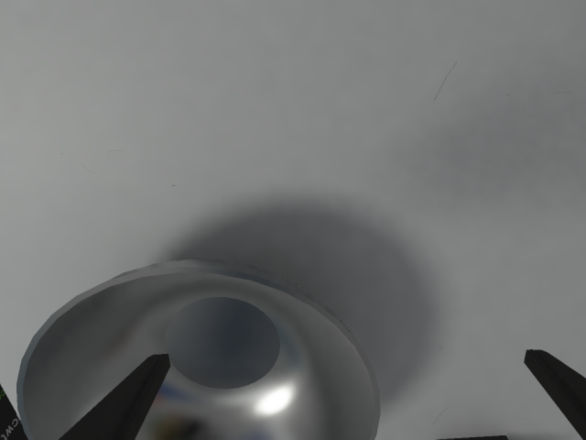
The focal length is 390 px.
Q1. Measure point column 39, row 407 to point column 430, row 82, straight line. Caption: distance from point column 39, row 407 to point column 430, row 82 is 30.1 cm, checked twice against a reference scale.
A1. 30.1 cm

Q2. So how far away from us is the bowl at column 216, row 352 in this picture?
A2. 29.3 cm

